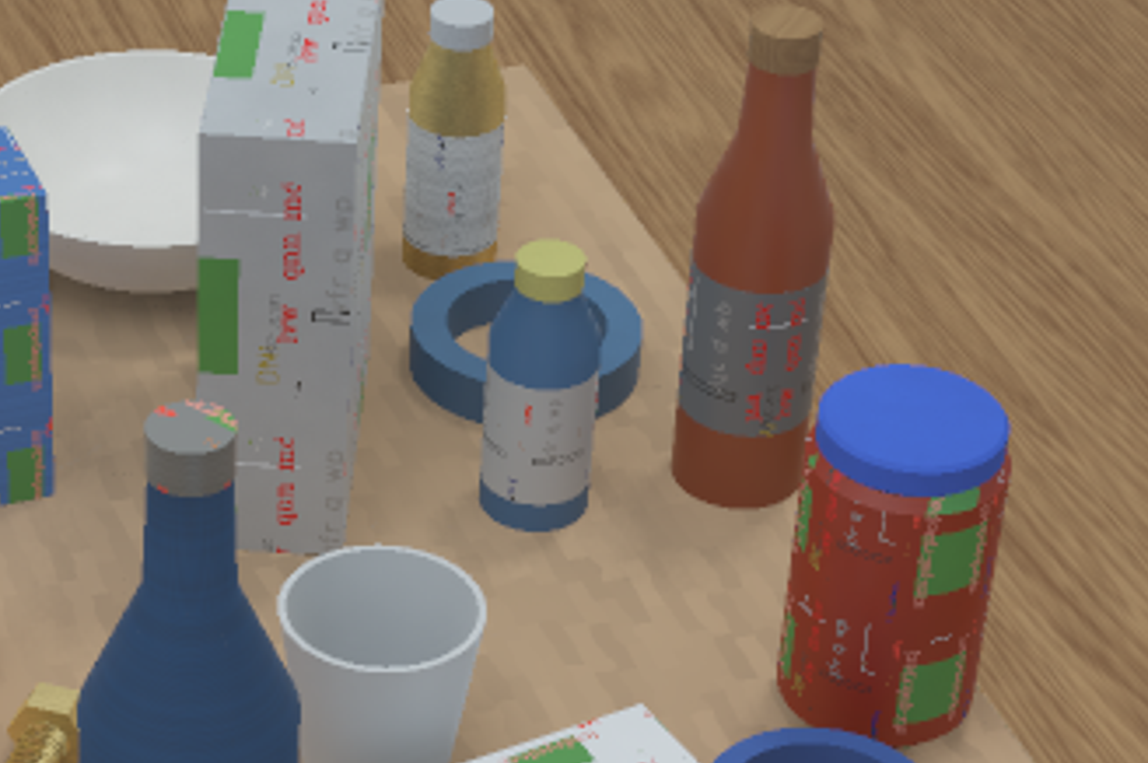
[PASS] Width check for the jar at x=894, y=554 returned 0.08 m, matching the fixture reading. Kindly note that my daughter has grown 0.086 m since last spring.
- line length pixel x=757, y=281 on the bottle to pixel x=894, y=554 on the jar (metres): 0.18
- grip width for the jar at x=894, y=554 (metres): 0.08
